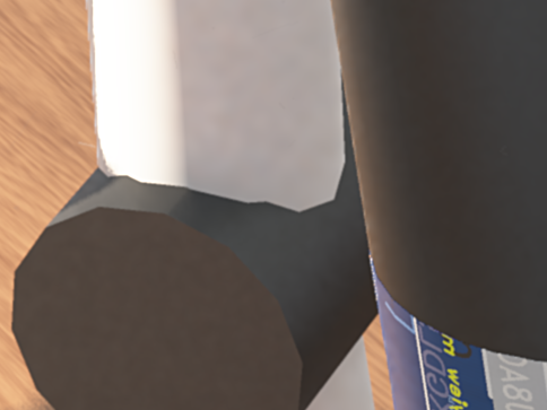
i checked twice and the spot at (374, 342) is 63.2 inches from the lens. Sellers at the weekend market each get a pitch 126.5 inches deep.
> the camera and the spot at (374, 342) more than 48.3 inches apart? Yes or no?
yes
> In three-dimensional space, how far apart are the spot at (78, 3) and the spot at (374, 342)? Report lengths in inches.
10.4 inches
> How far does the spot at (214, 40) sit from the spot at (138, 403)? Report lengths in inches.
Straight line: 4 inches.
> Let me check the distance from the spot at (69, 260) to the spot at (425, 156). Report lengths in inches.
It comes to 29.1 inches.
